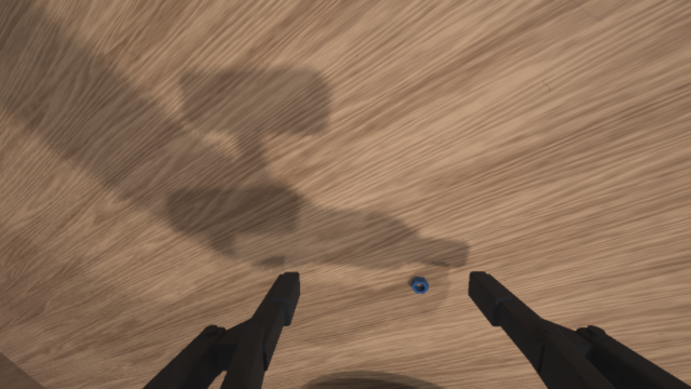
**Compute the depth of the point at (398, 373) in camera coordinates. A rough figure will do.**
roughly 9 inches

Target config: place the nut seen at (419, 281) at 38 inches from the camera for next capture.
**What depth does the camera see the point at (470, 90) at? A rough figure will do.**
roughly 5 inches

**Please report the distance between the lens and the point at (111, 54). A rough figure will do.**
roughly 6 inches

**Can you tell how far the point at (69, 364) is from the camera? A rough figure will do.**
roughly 14 inches

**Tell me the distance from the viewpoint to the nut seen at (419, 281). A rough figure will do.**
roughly 7 inches

